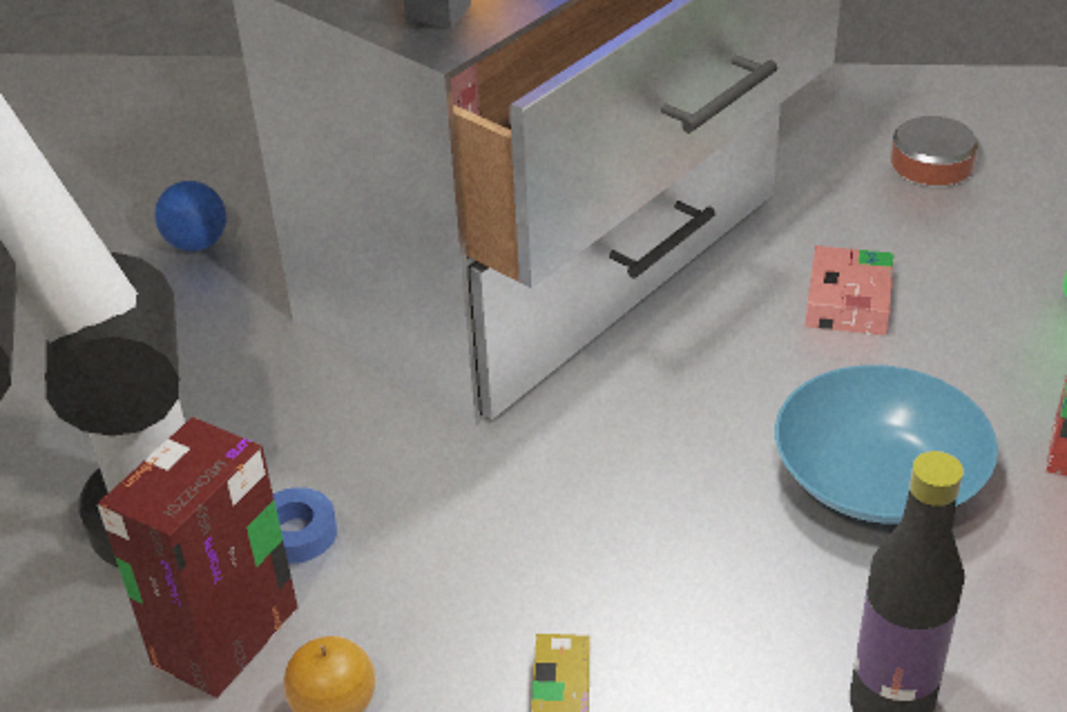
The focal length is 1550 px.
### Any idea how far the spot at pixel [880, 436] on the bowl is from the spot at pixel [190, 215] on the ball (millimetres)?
About 667 mm apart.

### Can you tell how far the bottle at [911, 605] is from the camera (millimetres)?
It's roughly 980 mm from the lens.

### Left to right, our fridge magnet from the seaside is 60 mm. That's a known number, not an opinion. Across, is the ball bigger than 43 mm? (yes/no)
Yes

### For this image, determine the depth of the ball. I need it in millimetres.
Depth: 1446 mm.

